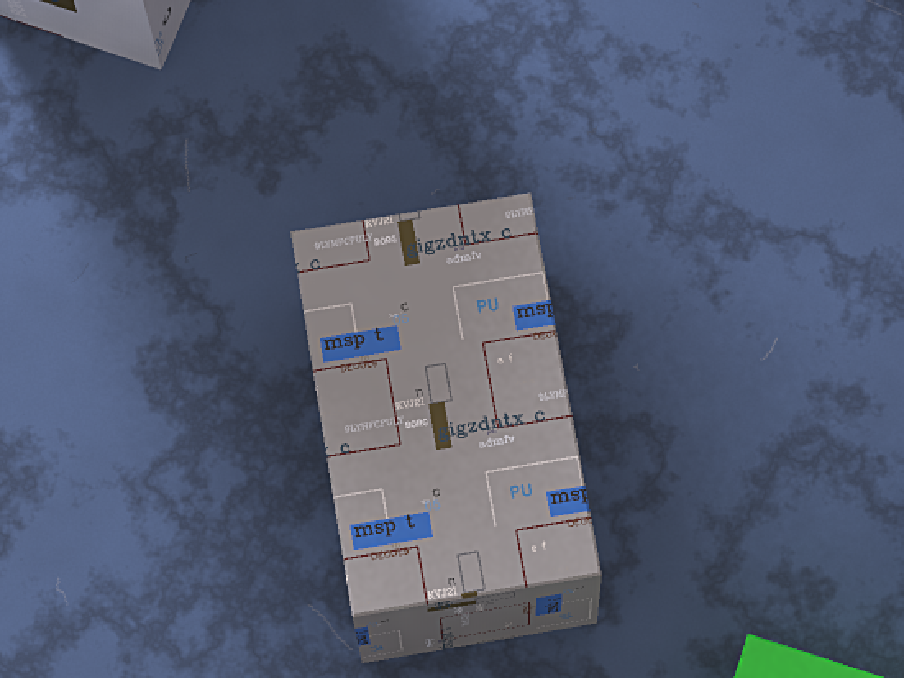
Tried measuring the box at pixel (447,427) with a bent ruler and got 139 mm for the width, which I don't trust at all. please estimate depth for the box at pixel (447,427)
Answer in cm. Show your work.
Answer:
Physical size ≈ 7.4 cm
Edges: (326, 447), (570, 406)
Apparent size = √((570 − 326)² + (447 − 406)²) = 247 px
Focal length ≈ 3300 px
Depth = focal length × physical size ÷ apparent size = 3300 × 7.4 ÷ 247 = 98.9 cm
